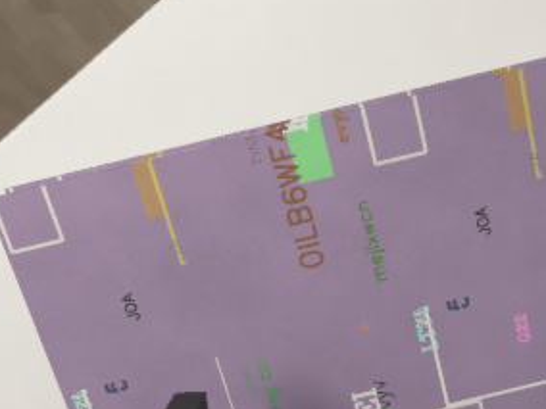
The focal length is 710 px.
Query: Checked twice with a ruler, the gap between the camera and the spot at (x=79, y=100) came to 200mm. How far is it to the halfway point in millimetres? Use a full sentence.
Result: That would be 100mm.
